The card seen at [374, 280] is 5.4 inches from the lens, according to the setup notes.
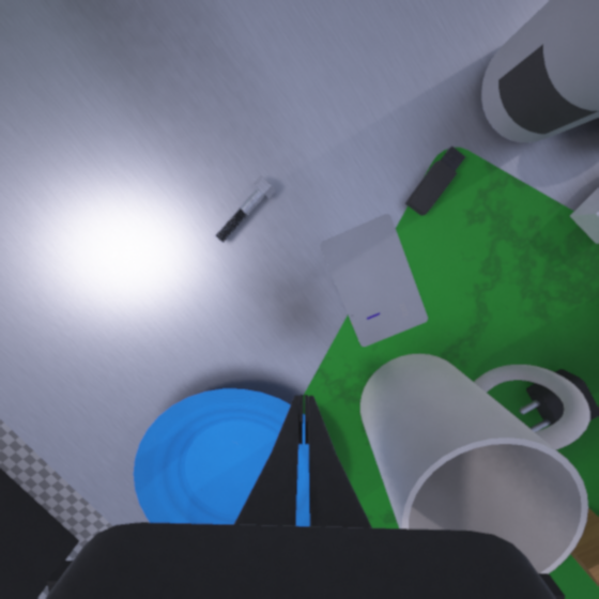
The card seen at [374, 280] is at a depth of 5.4 inches.
